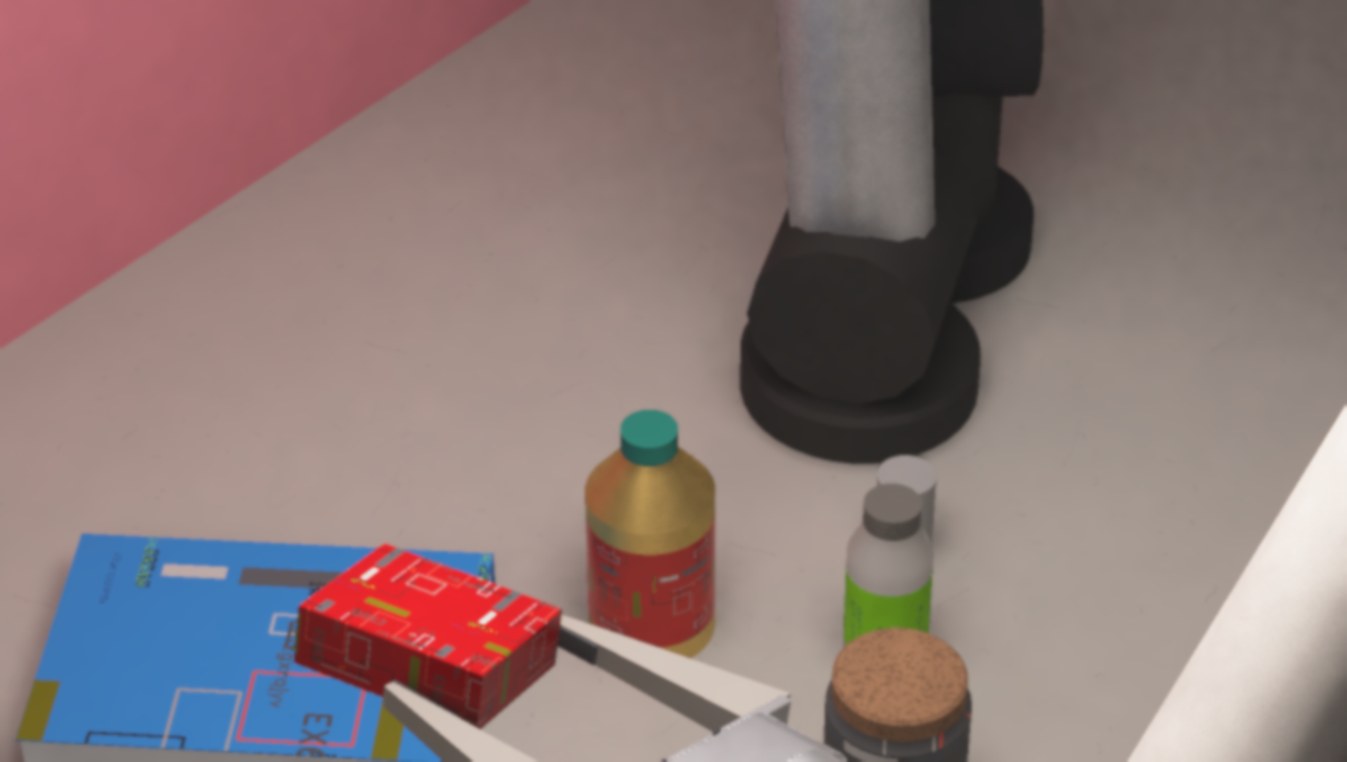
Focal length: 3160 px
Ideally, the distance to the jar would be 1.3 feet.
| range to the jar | 4.9 feet |
